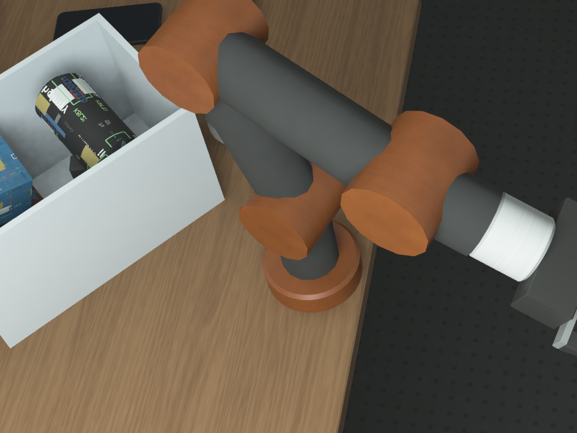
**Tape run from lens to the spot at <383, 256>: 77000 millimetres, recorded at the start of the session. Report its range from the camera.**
Roughly 2024 millimetres. The 77000 millimetres figure must have the wrong number or unit.

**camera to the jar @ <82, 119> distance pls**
I'd say 1249 millimetres.

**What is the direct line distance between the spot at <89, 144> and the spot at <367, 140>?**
approx 416 millimetres

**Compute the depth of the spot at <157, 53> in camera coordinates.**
About 988 millimetres.

